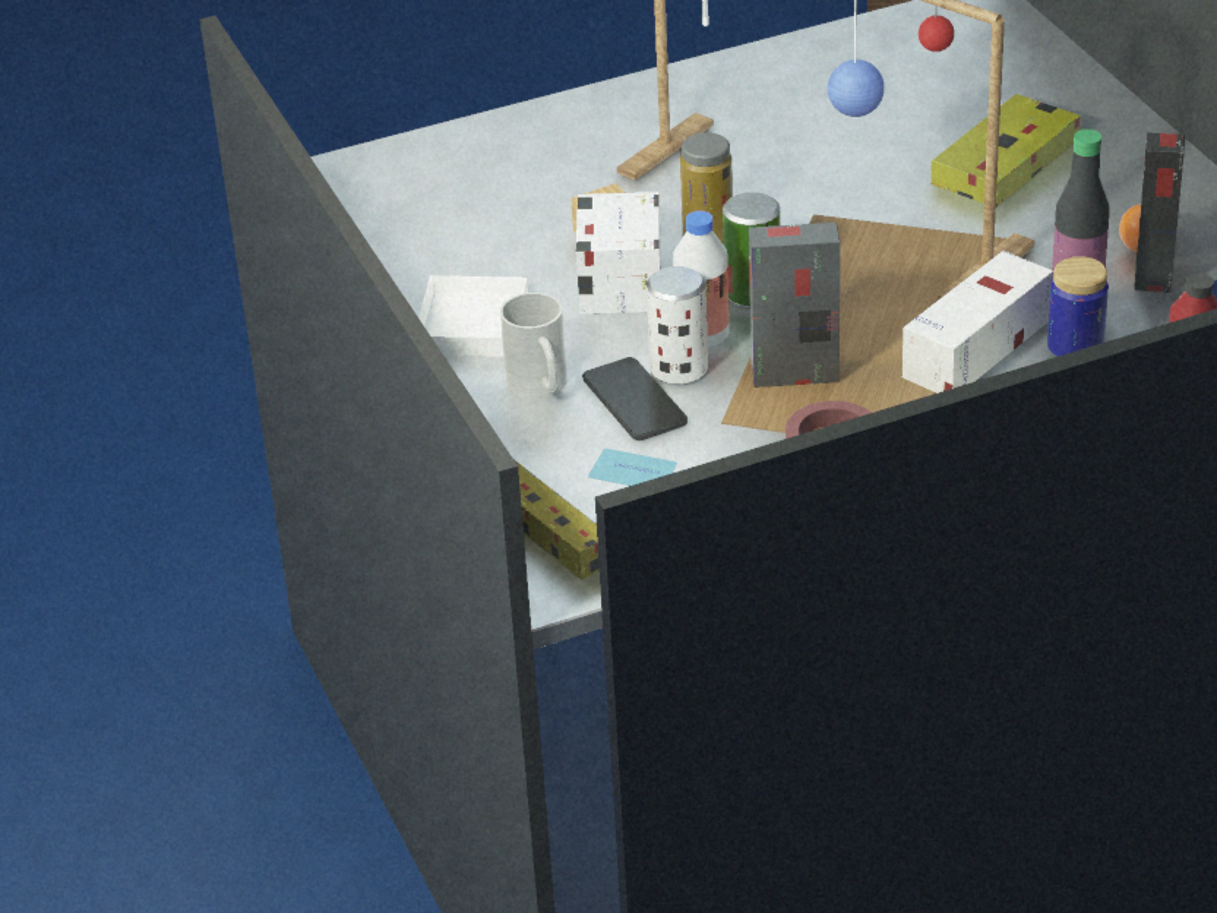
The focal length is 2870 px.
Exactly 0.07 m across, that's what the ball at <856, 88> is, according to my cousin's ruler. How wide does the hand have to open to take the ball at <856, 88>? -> 0.07 m
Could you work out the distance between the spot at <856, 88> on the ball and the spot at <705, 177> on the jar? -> approx. 0.22 m
